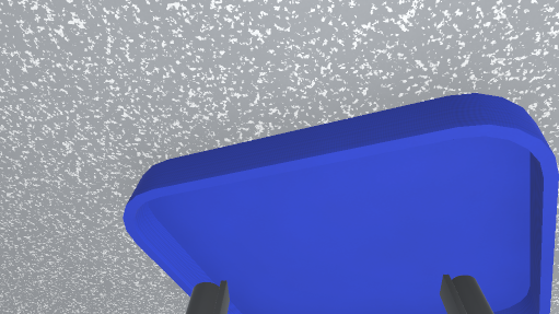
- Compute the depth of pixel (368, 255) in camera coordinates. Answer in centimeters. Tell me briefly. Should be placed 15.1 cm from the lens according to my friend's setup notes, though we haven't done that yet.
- Along the camera's viewing axis, pixel (368, 255) is 16.3 cm out.
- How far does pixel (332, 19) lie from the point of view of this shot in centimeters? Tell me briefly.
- Pixel (332, 19) sits 10.1 cm from the camera.
